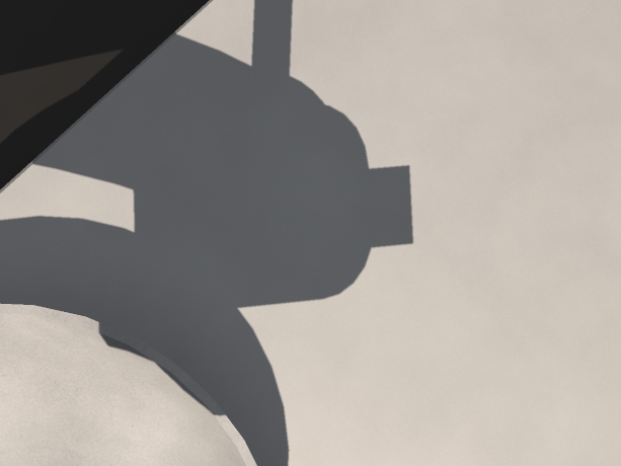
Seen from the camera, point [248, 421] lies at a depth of 207mm.
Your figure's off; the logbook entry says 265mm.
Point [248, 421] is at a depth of 265mm.
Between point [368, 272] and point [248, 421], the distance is 97mm.
